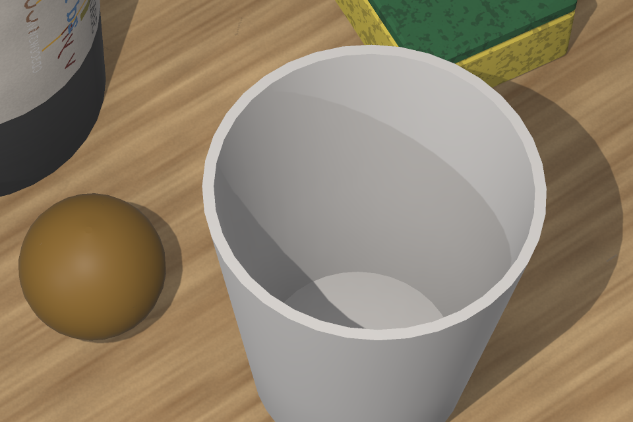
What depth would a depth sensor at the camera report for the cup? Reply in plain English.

Close to 74.3 centimetres.

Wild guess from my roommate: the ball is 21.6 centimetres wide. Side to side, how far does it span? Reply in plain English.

Probably around 4.2 centimetres.

